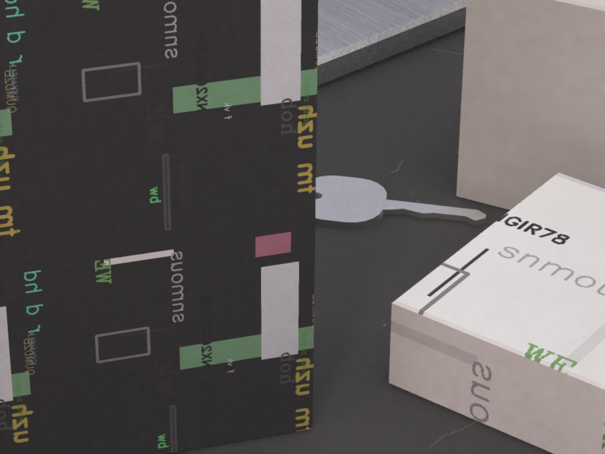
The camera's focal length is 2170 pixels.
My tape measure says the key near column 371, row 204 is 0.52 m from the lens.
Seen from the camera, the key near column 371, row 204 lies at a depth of 0.52 m.
